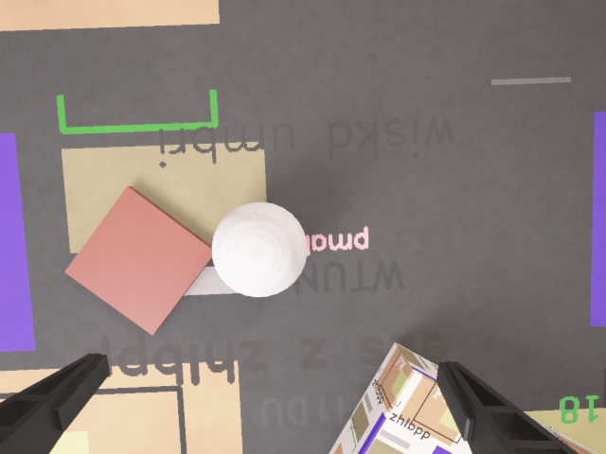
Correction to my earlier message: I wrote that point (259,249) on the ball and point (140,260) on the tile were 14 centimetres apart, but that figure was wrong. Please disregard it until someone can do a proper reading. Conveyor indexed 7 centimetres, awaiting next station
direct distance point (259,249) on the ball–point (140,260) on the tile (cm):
7
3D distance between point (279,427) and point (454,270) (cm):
11
